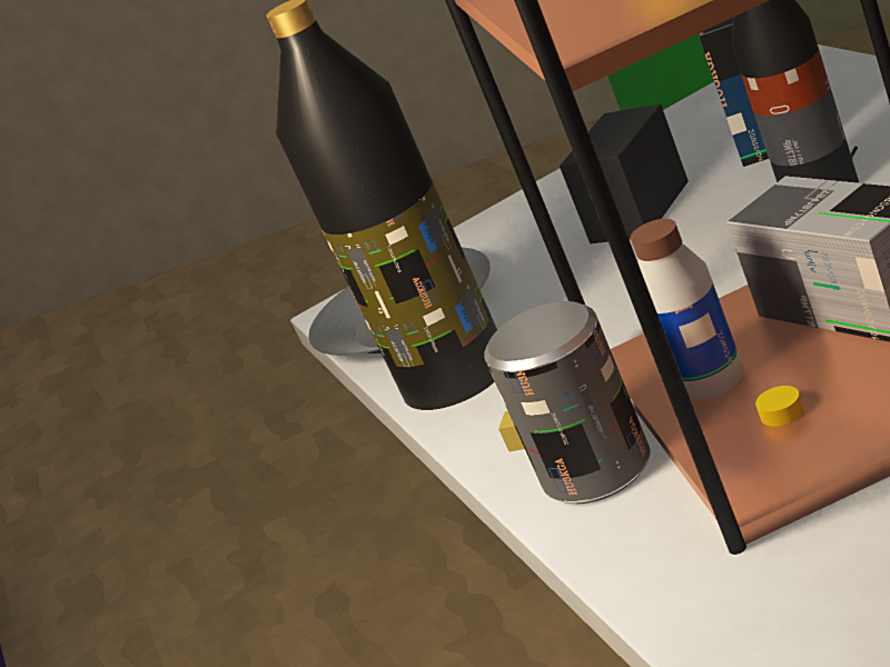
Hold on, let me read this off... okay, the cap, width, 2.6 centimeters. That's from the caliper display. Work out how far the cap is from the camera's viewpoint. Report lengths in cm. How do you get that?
True size = 2.6 cm (from the question)
Opposite edges: (759, 412), (800, 399)
Apparent size = sqrt((800 - 759)^2 + (412 - 399)^2) = 43 px
Focal length ≈ 1540 px
Depth = focal length * true size / apparent size = 1540 * 2.6 / 43 = 93.1 cm
